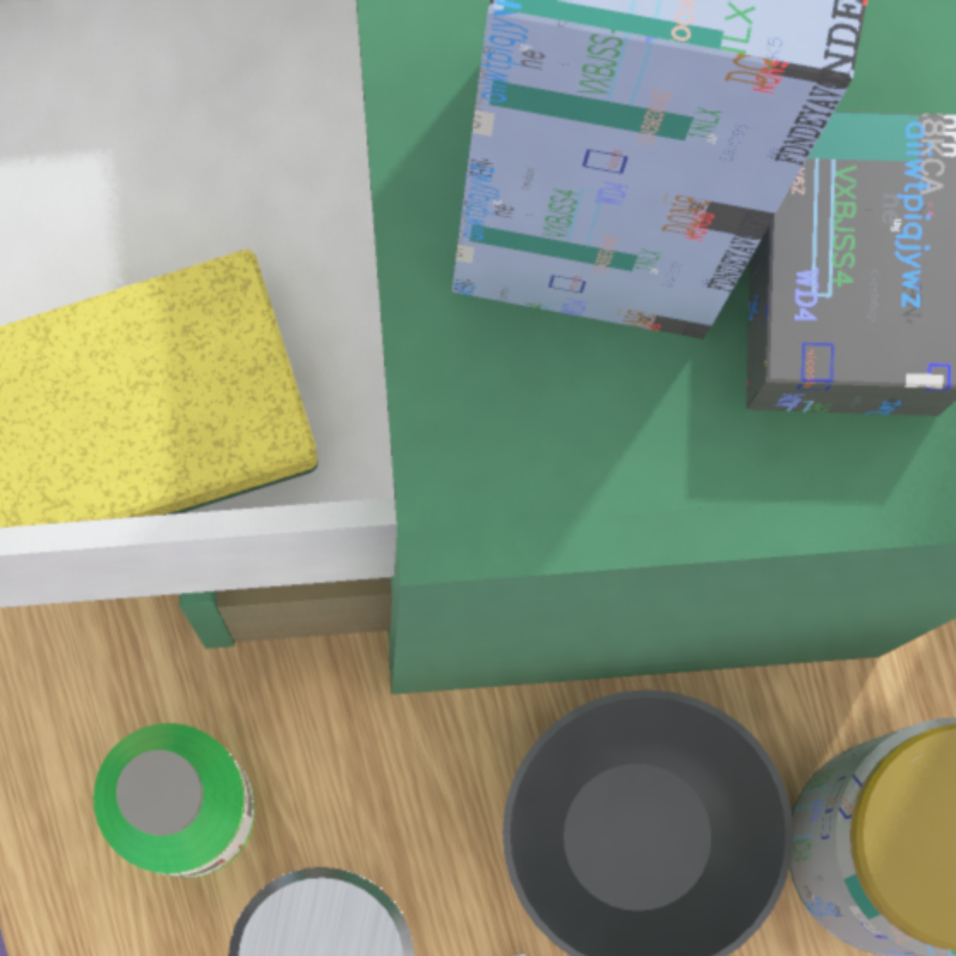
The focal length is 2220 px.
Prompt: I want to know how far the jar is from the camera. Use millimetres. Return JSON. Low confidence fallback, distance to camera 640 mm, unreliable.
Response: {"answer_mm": 779}

